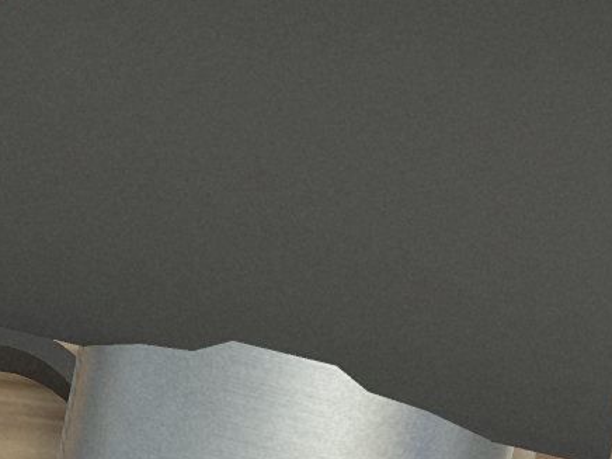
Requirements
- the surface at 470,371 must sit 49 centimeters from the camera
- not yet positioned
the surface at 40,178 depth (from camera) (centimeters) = 57
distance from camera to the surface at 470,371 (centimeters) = 57.5
